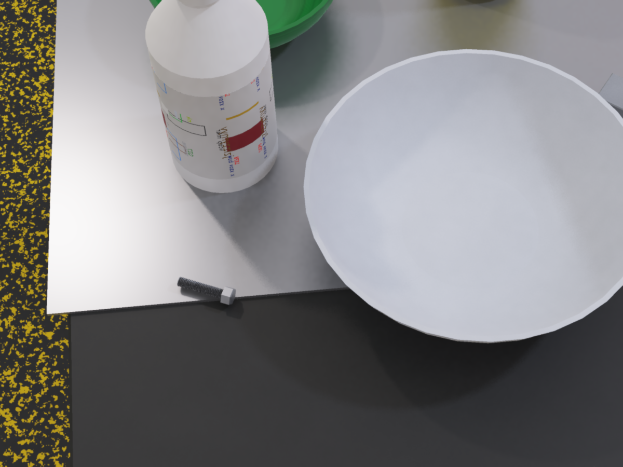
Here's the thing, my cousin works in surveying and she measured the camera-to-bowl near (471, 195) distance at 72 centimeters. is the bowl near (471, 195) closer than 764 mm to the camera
Yes.
